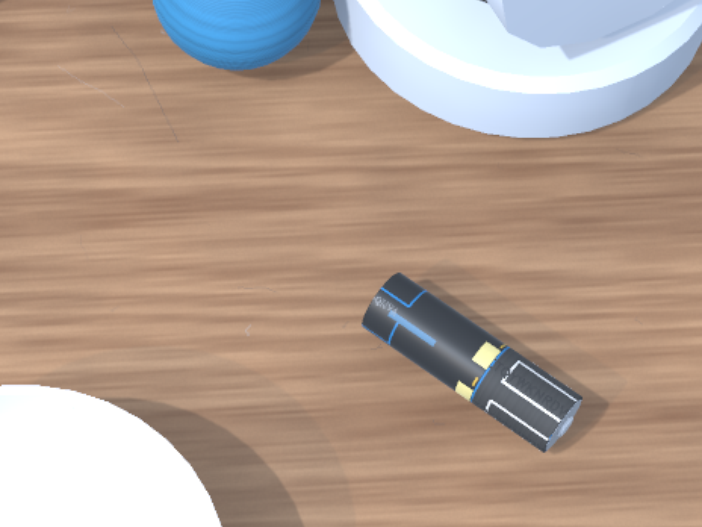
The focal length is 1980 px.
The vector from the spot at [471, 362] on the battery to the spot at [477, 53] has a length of 10.4 centimeters.
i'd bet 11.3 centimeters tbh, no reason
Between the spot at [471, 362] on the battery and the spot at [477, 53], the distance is 10.4 centimeters.
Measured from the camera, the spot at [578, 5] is 61.3 centimeters away.
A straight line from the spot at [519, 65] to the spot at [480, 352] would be 9.7 centimeters long.
